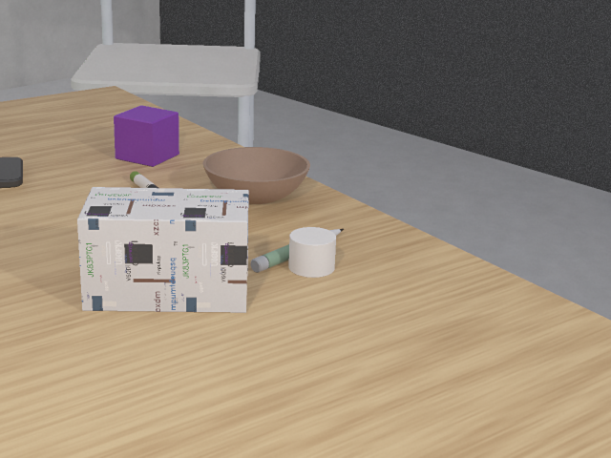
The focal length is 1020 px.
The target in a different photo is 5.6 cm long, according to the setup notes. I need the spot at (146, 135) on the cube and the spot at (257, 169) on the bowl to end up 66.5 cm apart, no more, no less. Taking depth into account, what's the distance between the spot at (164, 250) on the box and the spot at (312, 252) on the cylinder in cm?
13.1 cm
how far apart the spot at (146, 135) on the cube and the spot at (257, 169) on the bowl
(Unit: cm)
12.3 cm
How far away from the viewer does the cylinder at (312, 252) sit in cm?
81.2 cm
